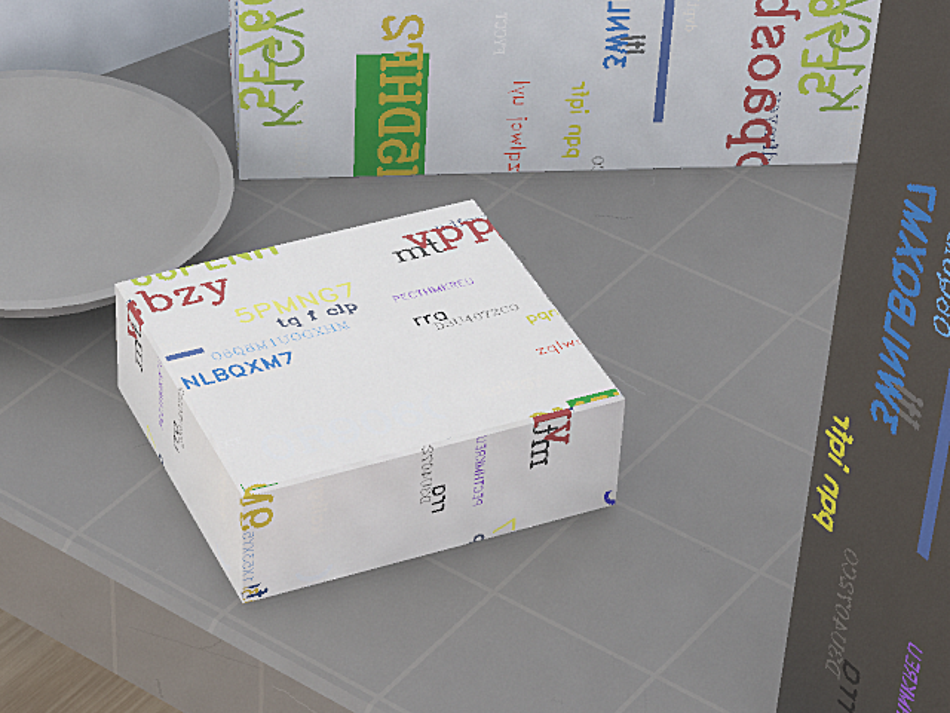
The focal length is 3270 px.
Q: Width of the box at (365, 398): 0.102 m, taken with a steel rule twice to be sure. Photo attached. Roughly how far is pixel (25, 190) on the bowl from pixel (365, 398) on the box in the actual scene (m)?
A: 0.15 m.
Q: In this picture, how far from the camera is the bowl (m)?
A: 0.851 m.
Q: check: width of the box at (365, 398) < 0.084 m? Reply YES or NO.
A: NO.
